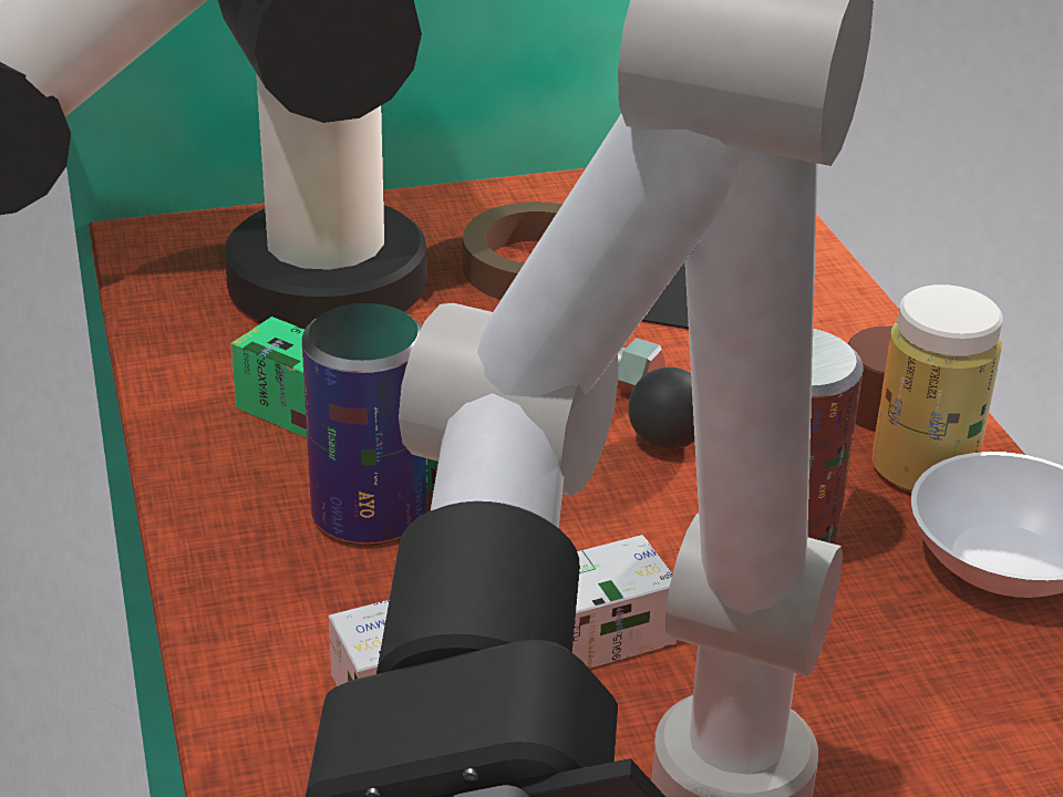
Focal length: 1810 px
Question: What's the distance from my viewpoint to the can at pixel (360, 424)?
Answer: 95.9 cm

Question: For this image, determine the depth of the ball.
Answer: 106.1 cm

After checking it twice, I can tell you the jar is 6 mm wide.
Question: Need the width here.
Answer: It looks closer to 6 cm, so I'd double-check that 6 mm.

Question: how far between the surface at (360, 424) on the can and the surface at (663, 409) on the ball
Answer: 19.6 cm

